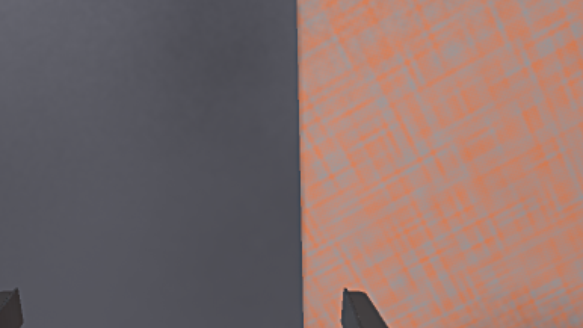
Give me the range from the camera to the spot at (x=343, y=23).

180 millimetres

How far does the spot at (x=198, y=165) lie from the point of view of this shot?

186 millimetres

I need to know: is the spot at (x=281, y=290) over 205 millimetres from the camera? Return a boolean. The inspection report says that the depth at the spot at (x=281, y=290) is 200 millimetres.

false

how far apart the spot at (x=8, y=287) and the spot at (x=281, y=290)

113 millimetres

